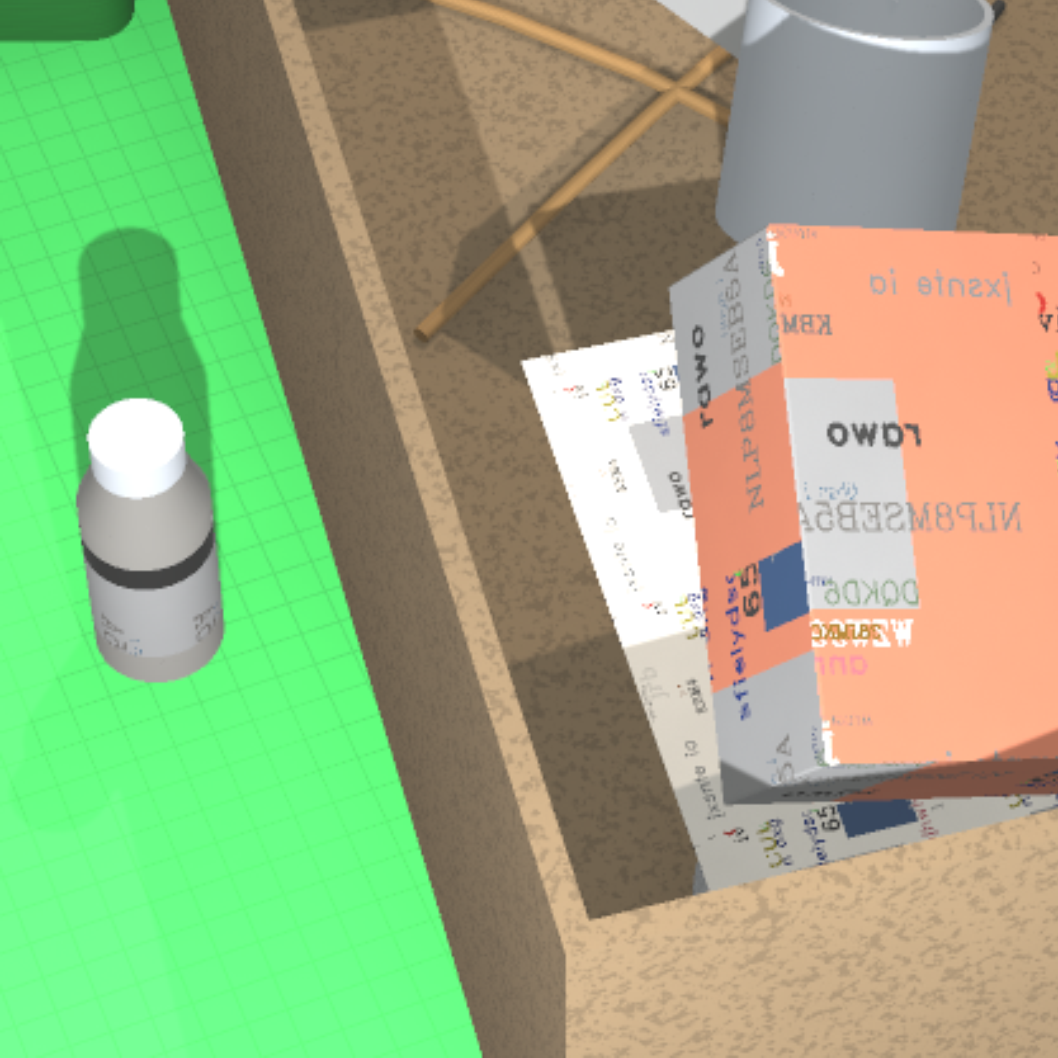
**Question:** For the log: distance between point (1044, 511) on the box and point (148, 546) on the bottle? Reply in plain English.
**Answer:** About 31 cm.

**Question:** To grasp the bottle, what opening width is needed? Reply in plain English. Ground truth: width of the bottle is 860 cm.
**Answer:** About 4 cm, going by the photo. Is 860 cm a typo?

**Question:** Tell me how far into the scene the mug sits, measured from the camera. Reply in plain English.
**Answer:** Around 141 cm.

